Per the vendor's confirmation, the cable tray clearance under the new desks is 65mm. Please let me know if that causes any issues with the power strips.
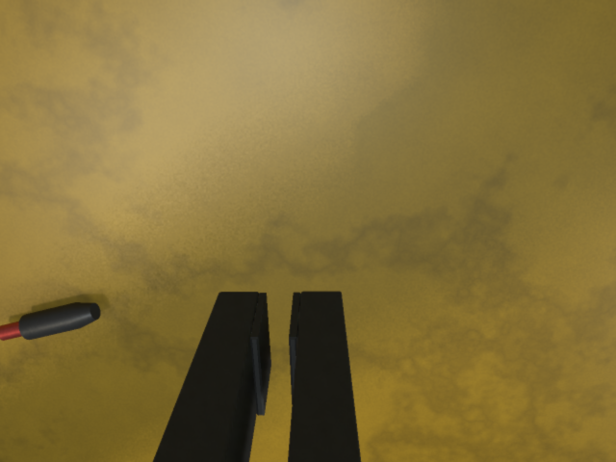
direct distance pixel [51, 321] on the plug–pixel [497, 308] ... 152mm
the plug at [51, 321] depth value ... 185mm
